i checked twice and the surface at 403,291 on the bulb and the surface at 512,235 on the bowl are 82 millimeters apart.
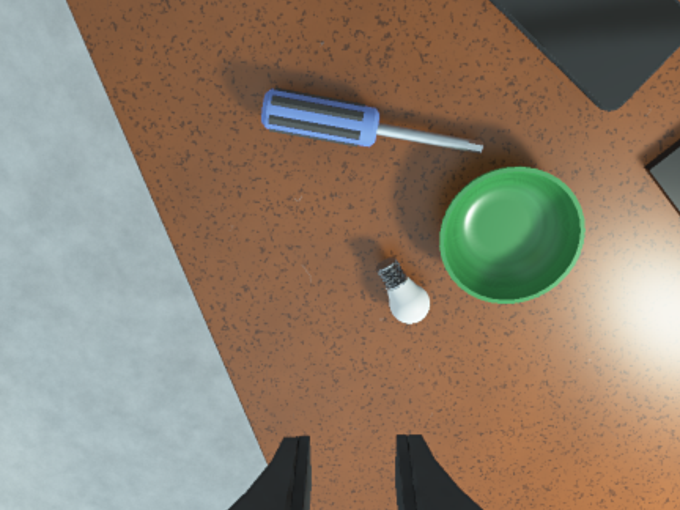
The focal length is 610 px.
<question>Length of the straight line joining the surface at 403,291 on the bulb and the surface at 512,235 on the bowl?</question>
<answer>82 millimeters</answer>
